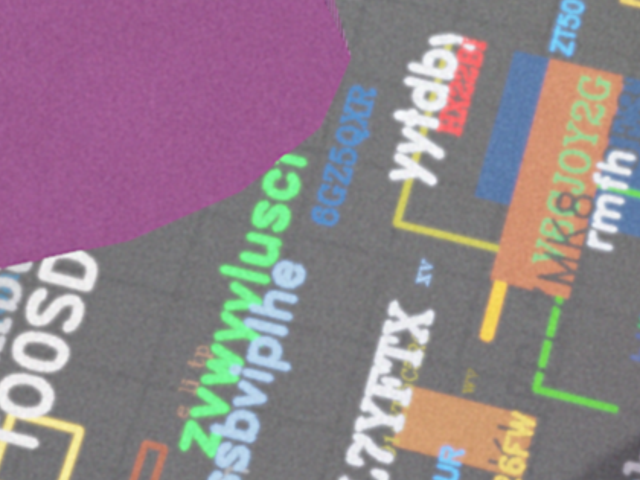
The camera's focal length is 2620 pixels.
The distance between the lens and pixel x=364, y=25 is 0.684 metres.
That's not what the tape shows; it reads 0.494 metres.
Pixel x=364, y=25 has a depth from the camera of 0.494 metres.
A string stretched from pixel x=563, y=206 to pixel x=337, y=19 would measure 0.267 metres.
